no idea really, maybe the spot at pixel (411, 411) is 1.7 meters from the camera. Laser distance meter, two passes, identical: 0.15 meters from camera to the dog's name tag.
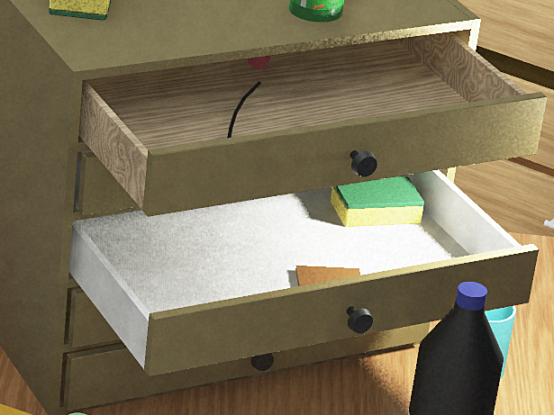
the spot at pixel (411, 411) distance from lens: 2.4 meters
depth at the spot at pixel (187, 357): 2.3 meters
